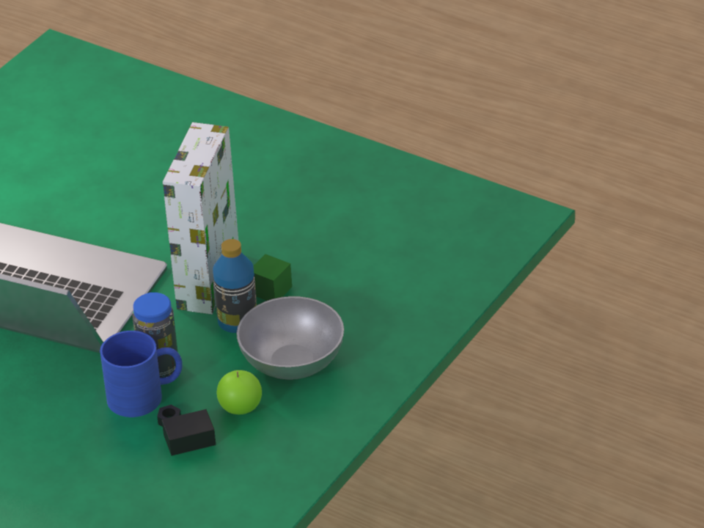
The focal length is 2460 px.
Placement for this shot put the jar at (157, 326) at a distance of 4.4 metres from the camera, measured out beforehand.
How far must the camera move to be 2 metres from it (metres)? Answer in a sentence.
It works out to 2.4 metres.
